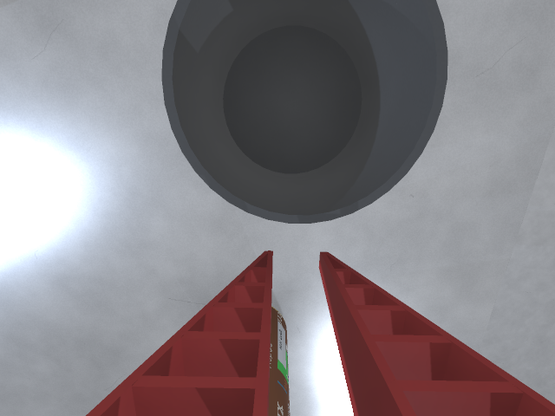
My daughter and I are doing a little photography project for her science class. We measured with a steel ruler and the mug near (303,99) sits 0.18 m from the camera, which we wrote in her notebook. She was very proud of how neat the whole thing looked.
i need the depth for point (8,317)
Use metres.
0.242 m
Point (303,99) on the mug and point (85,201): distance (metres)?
0.181 m
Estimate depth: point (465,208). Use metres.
0.208 m
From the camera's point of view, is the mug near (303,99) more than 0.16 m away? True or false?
true
